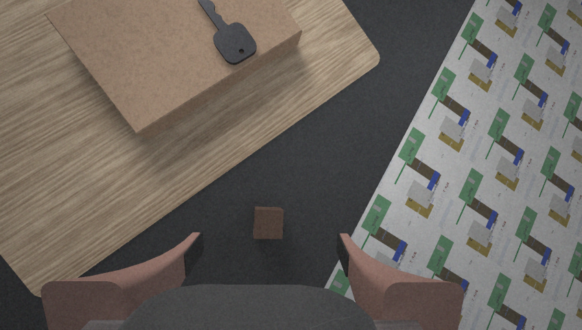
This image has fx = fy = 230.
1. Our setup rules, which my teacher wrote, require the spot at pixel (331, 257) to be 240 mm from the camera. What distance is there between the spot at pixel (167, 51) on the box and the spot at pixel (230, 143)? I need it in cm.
8
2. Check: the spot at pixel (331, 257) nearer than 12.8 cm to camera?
No.
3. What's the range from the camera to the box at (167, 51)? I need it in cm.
16.9
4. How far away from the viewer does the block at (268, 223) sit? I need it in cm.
17.2
